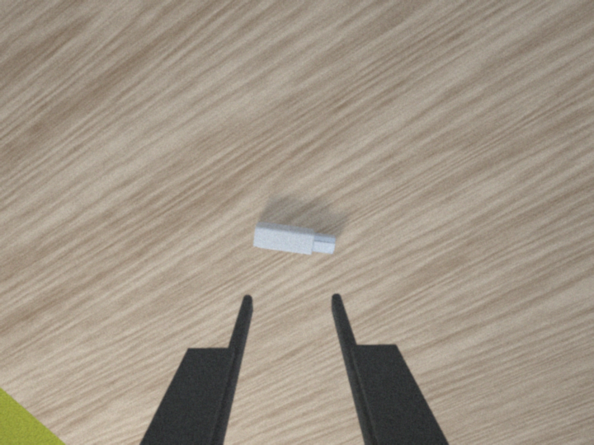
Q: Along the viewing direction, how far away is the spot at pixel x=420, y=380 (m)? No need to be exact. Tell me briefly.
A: Close to 0.25 m.
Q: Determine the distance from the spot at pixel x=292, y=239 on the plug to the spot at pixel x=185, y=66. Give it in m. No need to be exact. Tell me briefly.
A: Close to 0.13 m.
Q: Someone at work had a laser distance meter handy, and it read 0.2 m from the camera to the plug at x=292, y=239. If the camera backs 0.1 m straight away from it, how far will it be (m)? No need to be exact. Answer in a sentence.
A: That would be 0.3 m.
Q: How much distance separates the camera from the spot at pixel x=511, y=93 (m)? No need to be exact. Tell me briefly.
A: Depth: 0.18 m.
